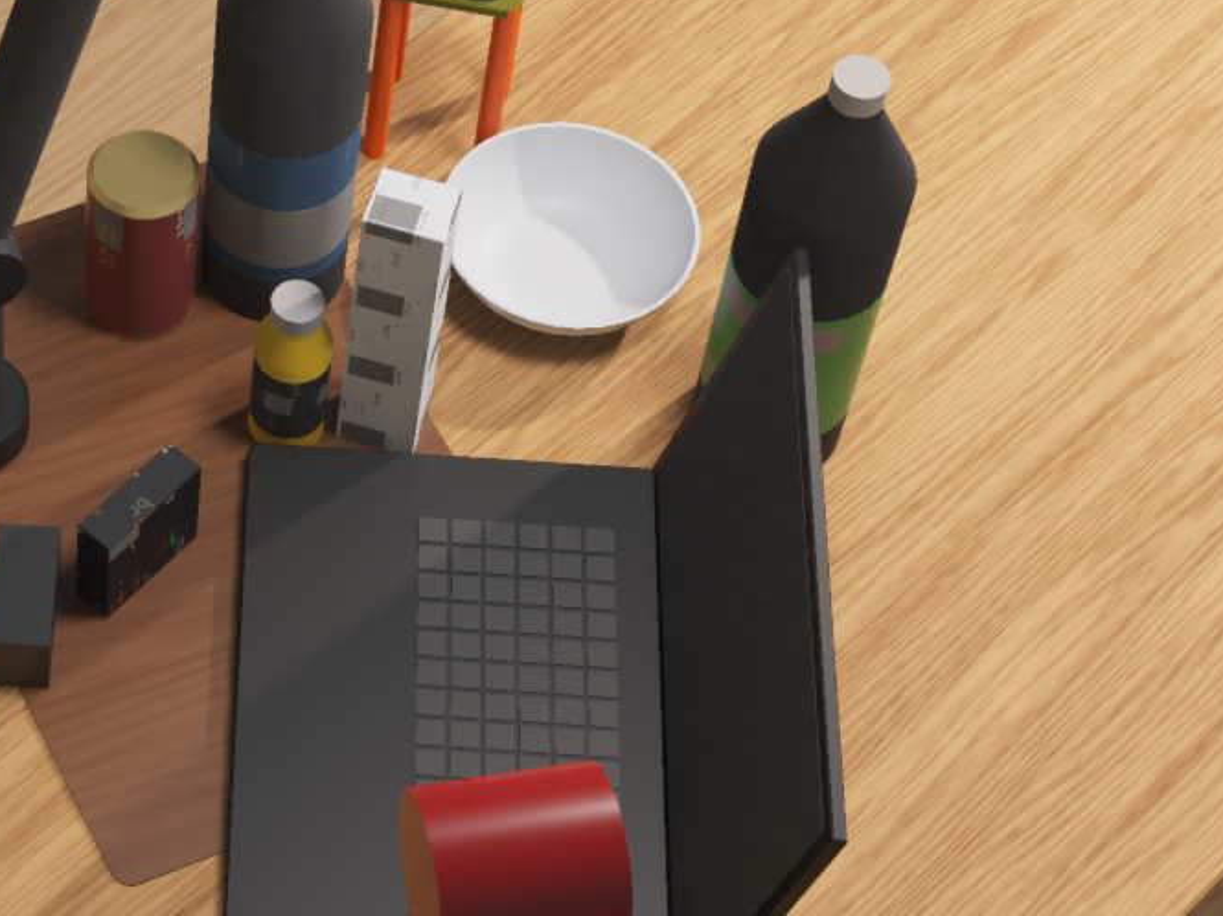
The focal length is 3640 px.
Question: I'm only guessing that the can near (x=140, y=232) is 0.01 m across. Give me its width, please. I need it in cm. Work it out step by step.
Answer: Depth: about 210.4 cm
Opposite edges: (85, 231), (195, 235)
Size in the image = sqrt((195 - 85)^2 + (235 - 231)^2) = 110 px
Actual size = depth * size in the image / focal length = 210.4 * 110 / 3640 = 6.4 cm
